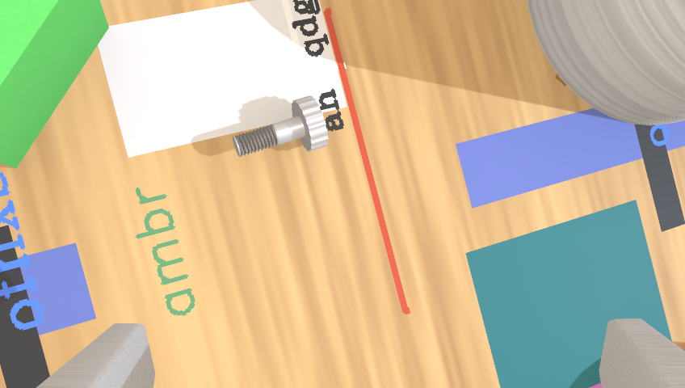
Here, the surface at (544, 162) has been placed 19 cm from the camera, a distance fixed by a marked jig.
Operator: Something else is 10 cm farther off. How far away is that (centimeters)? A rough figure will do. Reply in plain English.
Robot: That comes to 29 cm.
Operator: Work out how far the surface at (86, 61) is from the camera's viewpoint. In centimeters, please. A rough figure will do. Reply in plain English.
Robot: Seen from the camera, the surface at (86, 61) lies at a depth of 16 cm.
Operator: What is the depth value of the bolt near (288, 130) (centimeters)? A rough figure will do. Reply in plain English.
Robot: The camera sees the bolt near (288, 130) at a depth of 16 cm.
